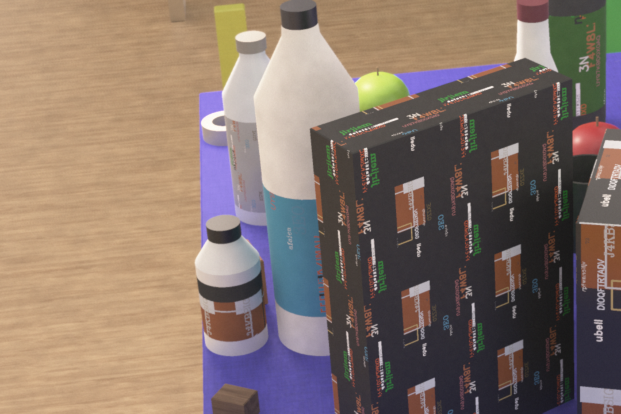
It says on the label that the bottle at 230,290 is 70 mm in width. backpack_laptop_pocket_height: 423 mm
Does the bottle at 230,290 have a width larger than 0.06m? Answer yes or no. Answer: Yes.
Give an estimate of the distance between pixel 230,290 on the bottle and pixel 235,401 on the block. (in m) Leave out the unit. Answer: 0.14
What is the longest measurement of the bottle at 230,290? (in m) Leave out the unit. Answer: 0.16
